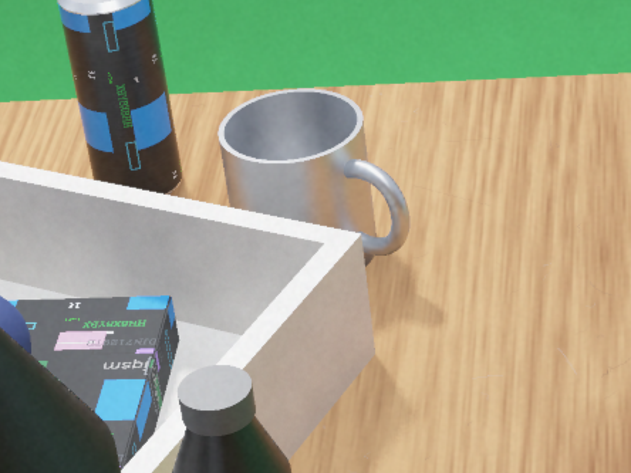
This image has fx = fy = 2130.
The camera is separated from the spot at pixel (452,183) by 124.3 cm.
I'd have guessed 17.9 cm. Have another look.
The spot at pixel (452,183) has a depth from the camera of 124.3 cm.
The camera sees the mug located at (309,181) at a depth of 113.2 cm.
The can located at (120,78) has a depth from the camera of 121.1 cm.
